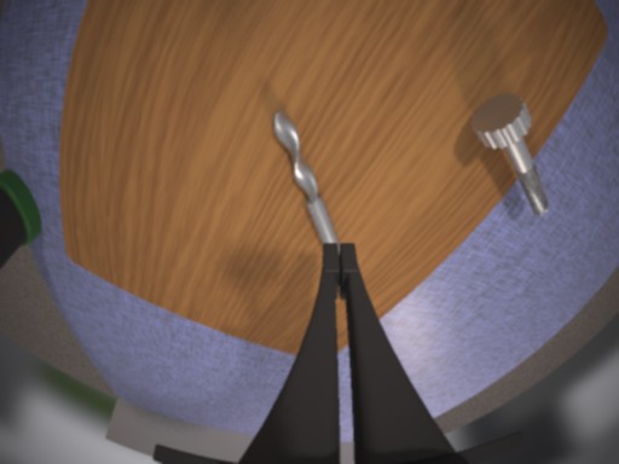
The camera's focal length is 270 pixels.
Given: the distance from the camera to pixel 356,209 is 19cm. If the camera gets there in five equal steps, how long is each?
3.8cm
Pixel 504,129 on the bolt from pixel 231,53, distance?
15.9cm
